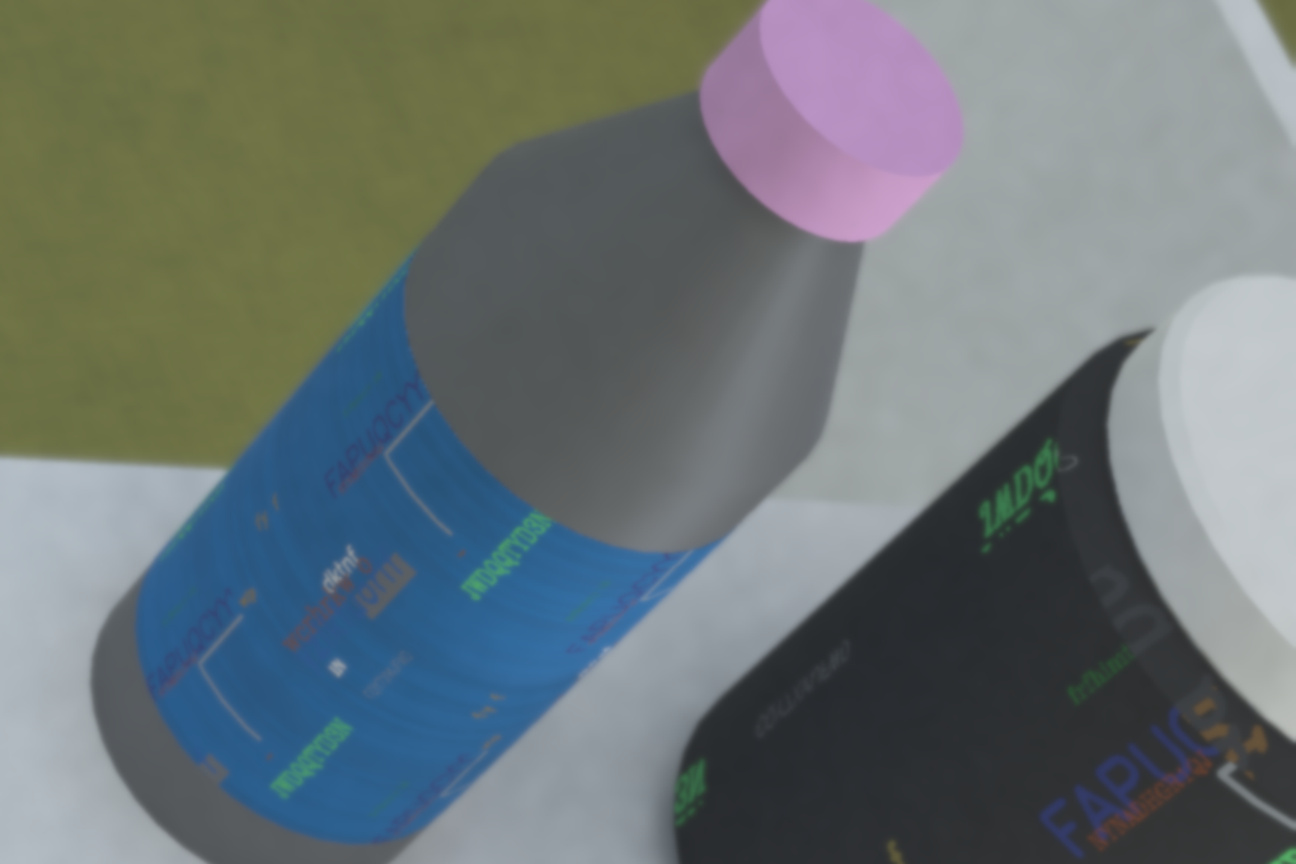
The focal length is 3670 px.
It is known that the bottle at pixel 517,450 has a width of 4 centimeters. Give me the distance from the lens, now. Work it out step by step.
True size = 4.0 cm, as given
Opposite edges: (388, 281), (682, 579)
Size in pixels = sqrt((682 - 388)**2 + (579 - 281)**2) = 419 px
Depth = focal length * true size / size in pixels = 3670 * 4.0 / 419 = 35.0 cm
